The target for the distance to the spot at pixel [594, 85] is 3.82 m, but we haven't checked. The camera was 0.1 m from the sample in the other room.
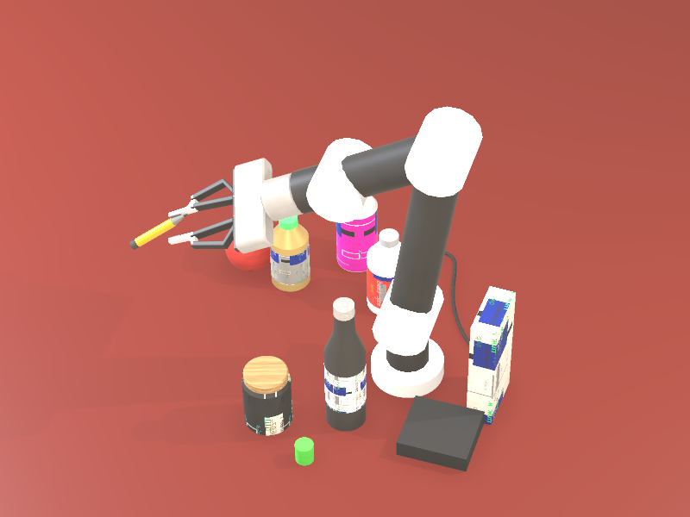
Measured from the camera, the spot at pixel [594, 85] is 3.16 m away.
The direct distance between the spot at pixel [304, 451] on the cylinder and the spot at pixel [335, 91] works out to 0.88 m.
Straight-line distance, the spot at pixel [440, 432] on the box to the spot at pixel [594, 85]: 0.91 m.
